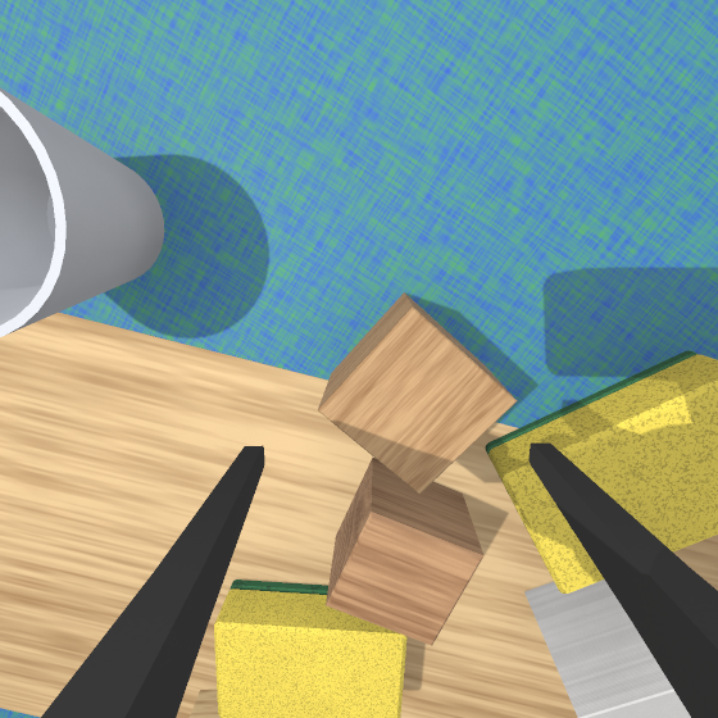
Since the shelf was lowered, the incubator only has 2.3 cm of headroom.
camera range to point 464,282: 20.1 cm
